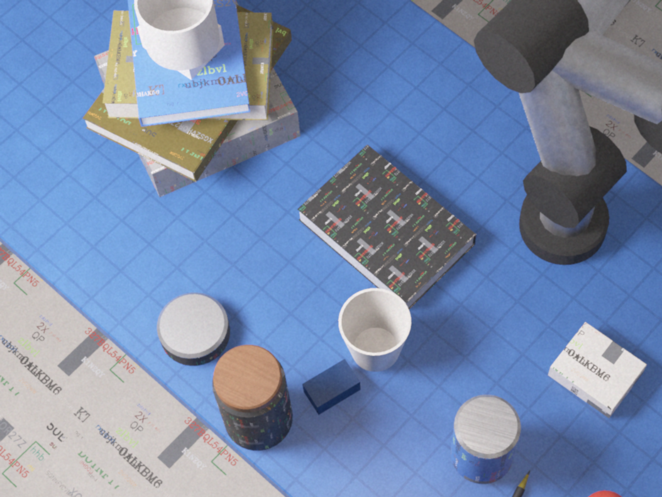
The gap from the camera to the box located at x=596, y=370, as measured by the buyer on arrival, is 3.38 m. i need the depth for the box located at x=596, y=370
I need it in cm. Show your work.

Distance from the camera = 338.0 cm (as stated)
No estimate is needed, so the answer is 338.0 cm.
